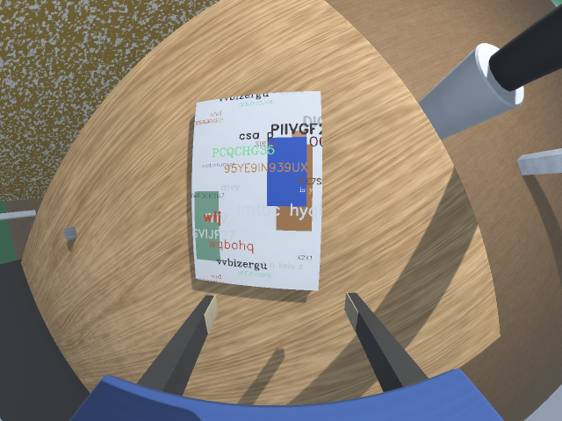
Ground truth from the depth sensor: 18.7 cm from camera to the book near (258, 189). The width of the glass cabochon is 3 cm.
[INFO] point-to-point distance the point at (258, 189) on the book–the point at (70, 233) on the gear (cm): 31
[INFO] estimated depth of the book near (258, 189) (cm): 18.7
